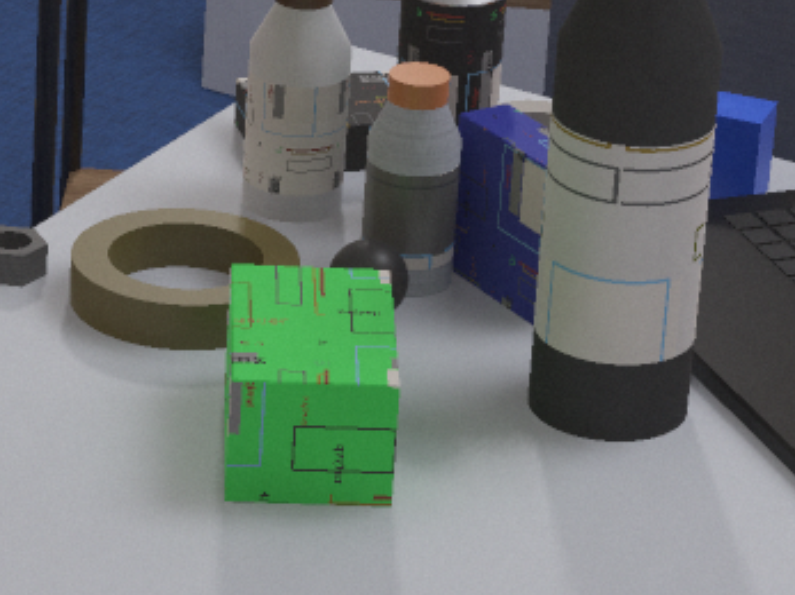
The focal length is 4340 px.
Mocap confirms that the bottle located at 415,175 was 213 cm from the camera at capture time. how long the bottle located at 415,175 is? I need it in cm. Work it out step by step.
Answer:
Distance from the camera ≈ 213.0 cm (as stated)
Opposite edges: (405, 264), (420, 63)
Span in pixels = √((420 - 405)² + (264 - 63)²) = 202 px
True span = distance from the camera × span in pixels / focal length = 213.0 × 202 / 4340 = 9.9 cm
